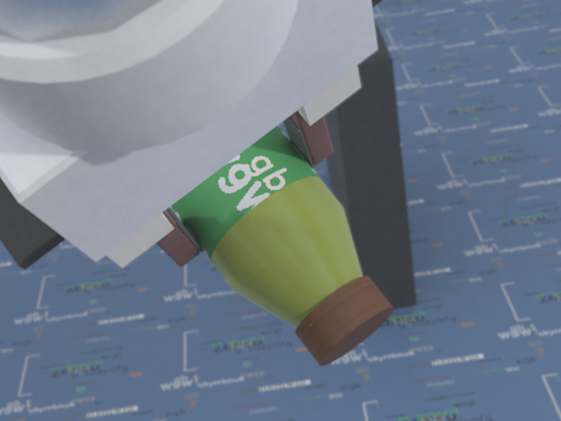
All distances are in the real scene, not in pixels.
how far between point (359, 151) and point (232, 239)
141cm

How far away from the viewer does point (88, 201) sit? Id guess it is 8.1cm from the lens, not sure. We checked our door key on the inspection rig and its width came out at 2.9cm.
26.3cm

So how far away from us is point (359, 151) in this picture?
178.4cm

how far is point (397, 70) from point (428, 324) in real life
107.2cm

